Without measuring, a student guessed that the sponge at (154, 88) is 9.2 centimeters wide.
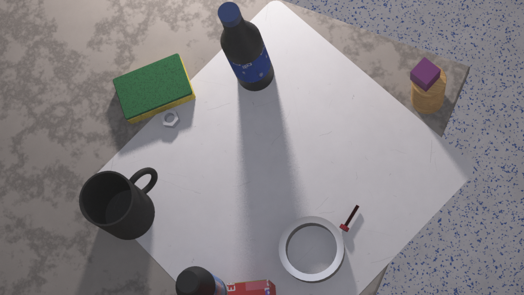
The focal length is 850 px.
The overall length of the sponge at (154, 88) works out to 11.7 centimeters.
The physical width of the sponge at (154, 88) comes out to 8 centimeters.
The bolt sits 126.7 centimeters from the camera.
